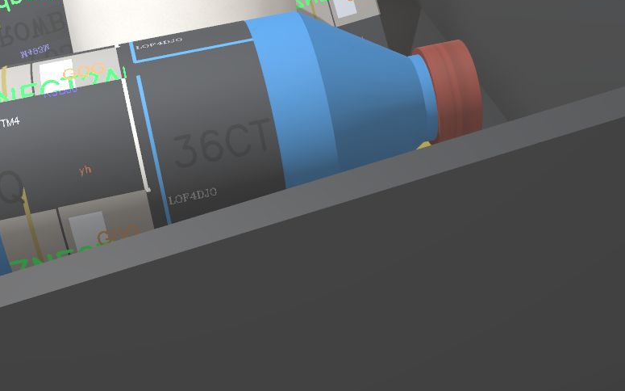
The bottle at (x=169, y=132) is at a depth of 12.9 inches.
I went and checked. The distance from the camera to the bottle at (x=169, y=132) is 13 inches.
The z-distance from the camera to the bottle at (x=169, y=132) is 13 inches.
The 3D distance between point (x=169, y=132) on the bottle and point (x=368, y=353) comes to 3.2 inches.
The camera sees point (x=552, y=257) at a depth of 12.9 inches.
